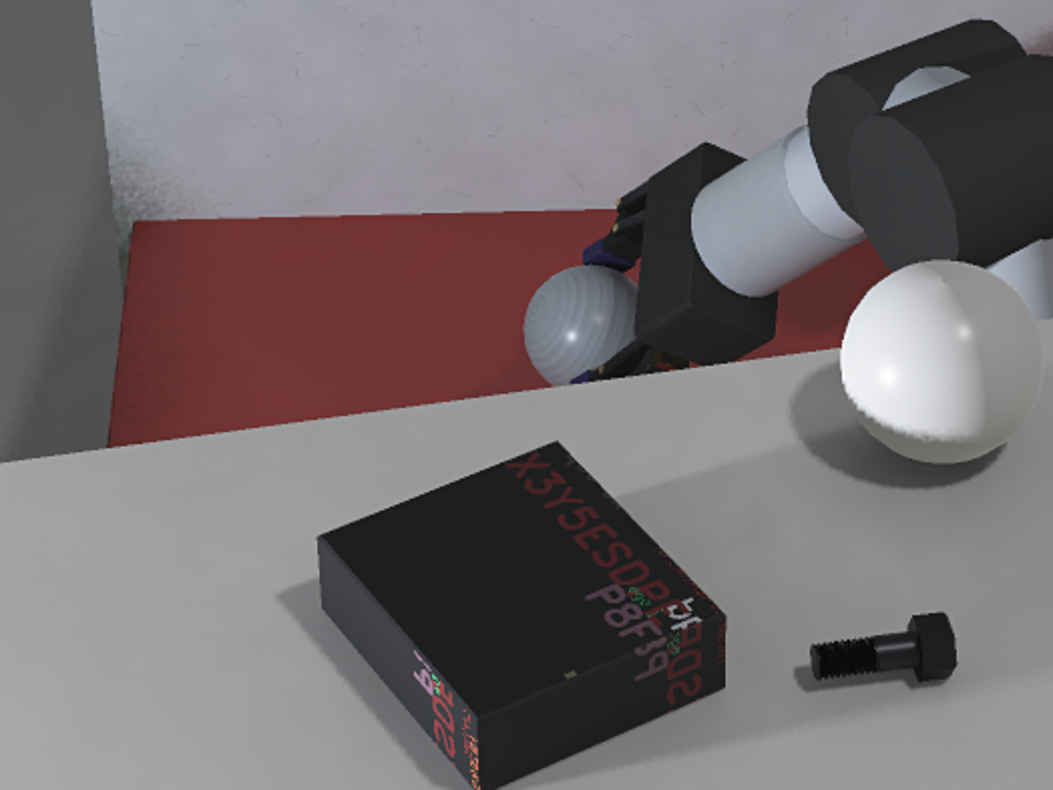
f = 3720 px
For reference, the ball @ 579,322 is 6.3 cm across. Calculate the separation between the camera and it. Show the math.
True size = 6.3 cm (your figure)
Edges: (530, 358), (627, 280)
Size in pixels = sqrt((627 - 530)^2 + (358 - 280)^2) = 124 px
Distance from the camera = focal length * true size / size in pixels = 3720 * 6.3 / 124 = 189.0 cm
